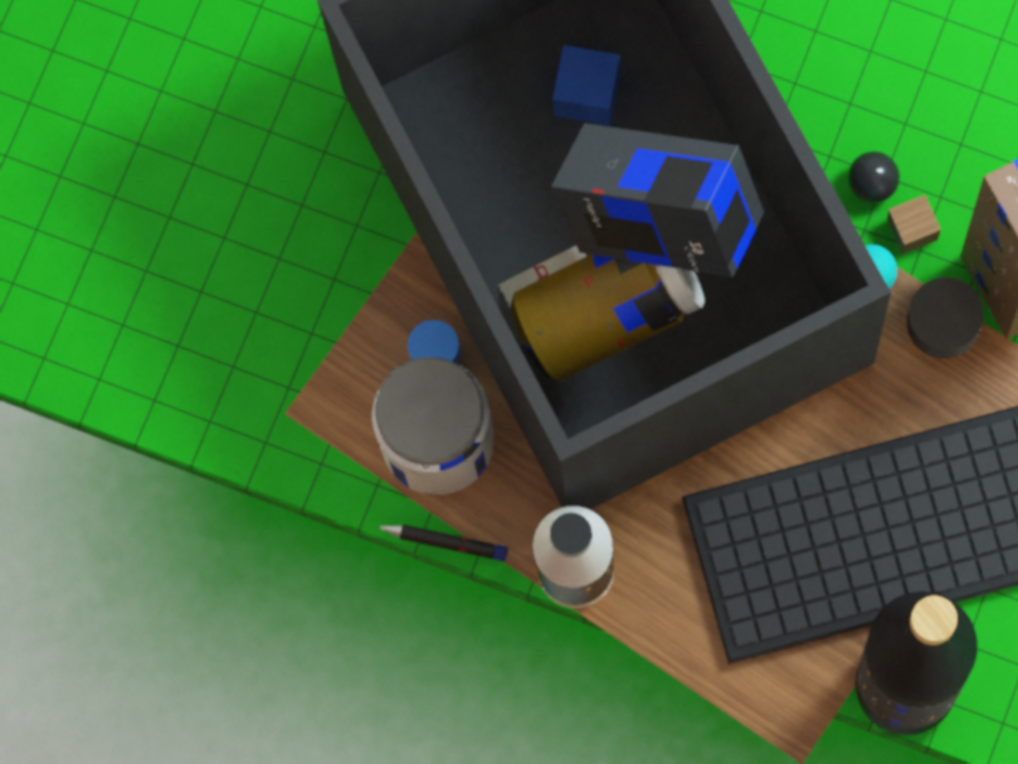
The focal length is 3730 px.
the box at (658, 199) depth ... 2.57 m
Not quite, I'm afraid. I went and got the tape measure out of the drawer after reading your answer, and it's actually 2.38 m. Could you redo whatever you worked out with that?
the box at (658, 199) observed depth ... 2.38 m
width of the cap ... 0.05 m
